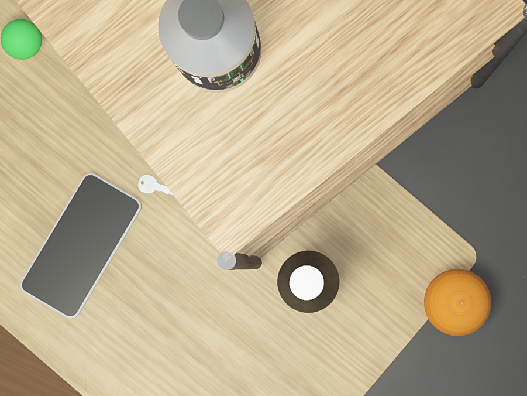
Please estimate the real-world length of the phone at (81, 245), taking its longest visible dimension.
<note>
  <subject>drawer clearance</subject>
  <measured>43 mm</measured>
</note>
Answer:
Roughly 144 mm
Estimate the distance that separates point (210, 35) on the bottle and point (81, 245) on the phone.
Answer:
Roughly 564 mm
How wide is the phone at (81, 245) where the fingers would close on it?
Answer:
Roughly 71 mm
